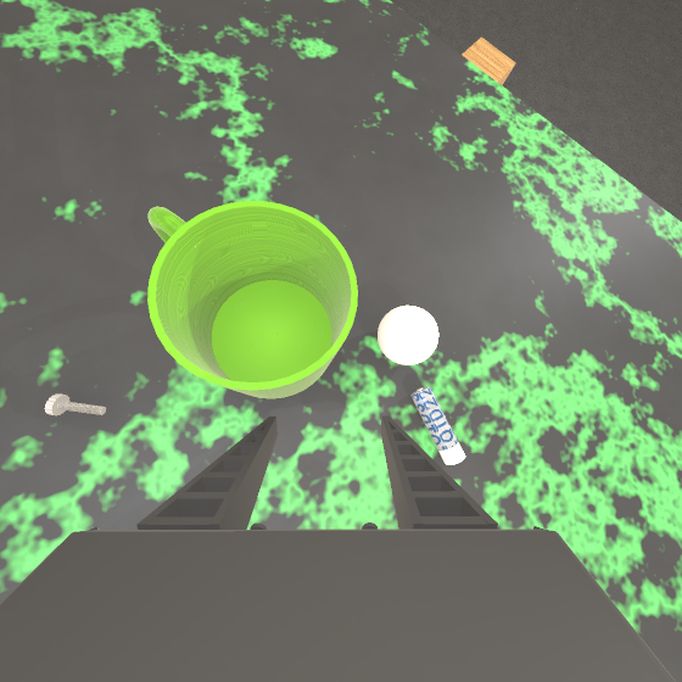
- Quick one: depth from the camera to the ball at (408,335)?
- 17.1 cm
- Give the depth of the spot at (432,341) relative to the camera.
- 17.5 cm
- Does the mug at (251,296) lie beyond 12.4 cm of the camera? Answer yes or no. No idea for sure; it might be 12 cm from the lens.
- Yes
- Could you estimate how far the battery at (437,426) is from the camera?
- 18.5 cm
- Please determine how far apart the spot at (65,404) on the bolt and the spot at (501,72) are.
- 153 cm
